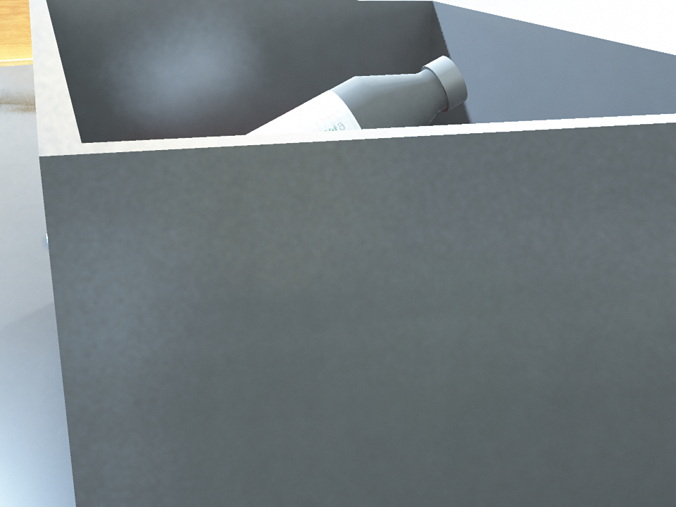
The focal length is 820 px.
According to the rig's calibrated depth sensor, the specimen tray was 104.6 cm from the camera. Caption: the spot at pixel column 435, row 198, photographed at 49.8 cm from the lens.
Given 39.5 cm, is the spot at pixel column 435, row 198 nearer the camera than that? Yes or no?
No.
